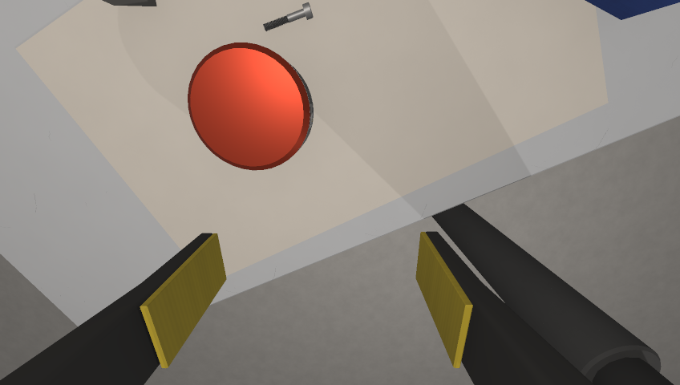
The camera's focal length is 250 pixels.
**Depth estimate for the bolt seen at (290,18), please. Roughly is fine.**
18 cm

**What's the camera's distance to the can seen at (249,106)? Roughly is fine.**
17 cm

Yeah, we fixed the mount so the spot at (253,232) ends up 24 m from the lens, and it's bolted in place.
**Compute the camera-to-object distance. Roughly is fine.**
About 24 cm, going by the photo. Is 24 m a typo?

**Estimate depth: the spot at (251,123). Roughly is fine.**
17 cm

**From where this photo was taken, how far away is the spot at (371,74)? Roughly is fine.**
19 cm

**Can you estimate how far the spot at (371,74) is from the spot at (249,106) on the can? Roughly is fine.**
10 cm

